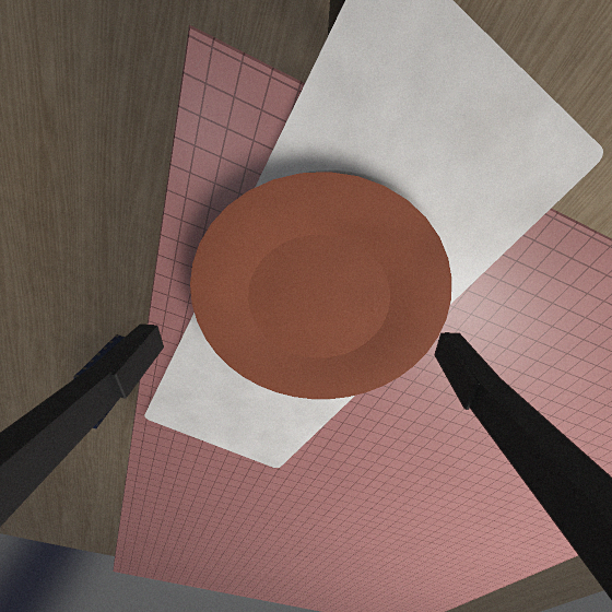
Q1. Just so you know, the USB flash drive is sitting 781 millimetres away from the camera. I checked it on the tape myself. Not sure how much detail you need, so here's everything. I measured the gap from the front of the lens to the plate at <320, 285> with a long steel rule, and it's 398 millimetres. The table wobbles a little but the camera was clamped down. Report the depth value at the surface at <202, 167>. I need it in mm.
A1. 336 millimetres

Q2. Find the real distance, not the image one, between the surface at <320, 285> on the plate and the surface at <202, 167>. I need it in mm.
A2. 204 millimetres

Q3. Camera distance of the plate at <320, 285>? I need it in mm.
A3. 398 millimetres

